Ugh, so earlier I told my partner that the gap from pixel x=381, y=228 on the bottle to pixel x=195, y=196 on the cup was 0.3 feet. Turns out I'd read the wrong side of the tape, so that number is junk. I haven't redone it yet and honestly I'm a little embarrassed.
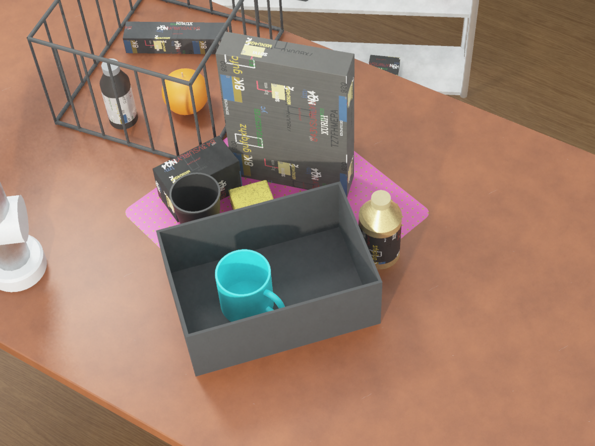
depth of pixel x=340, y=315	5.5 feet
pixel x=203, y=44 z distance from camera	6.8 feet
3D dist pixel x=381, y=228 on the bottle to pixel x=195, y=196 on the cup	1.1 feet
